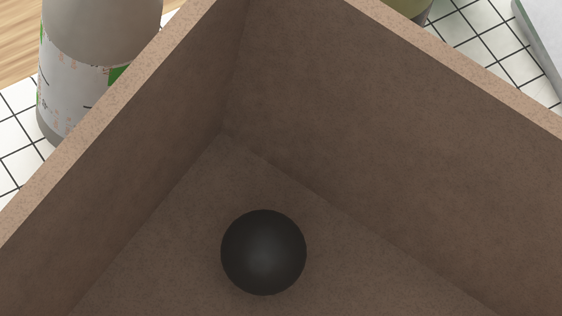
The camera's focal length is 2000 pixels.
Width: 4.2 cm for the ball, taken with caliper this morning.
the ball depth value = 96.9 cm
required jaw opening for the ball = 4.2 cm
